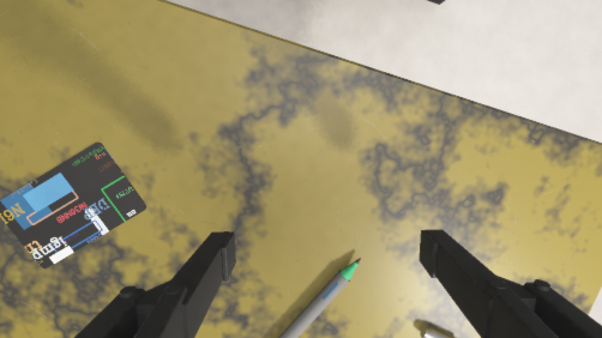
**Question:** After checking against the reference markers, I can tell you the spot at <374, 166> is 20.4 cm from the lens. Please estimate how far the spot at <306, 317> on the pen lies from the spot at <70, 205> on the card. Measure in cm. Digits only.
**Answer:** 17.8

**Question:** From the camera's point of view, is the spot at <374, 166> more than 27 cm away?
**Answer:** No

